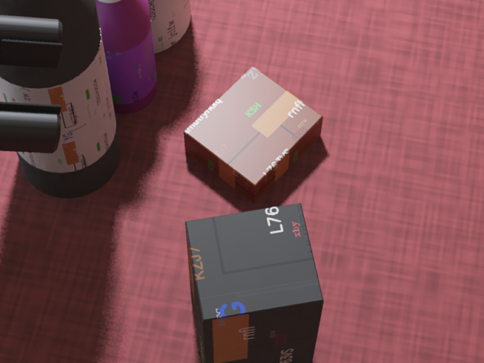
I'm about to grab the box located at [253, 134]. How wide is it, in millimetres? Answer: 83 mm.
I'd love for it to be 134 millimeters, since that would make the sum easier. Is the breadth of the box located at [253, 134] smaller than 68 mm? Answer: Nope.
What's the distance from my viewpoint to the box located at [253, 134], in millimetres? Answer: 844 mm.
